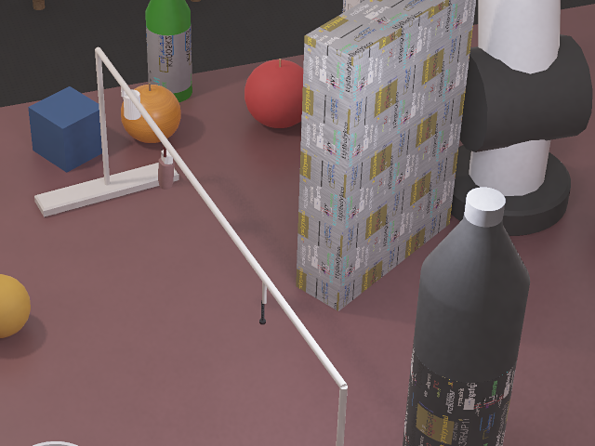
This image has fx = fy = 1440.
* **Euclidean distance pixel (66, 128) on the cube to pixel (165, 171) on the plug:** 10.1 inches
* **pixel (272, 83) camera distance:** 65.7 inches
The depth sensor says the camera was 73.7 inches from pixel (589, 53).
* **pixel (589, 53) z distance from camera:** 73.7 inches
